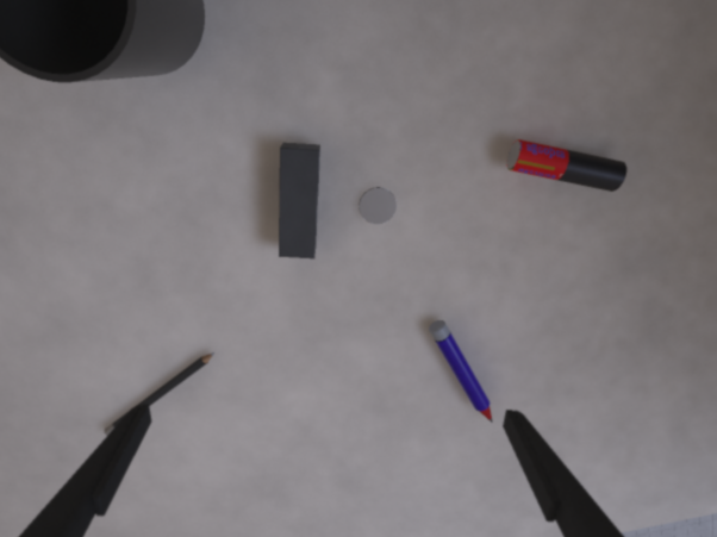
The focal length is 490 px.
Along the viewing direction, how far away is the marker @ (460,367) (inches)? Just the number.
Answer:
13.7
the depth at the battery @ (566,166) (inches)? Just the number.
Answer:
11.4
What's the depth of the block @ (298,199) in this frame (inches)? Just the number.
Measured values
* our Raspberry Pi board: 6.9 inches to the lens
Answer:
11.3
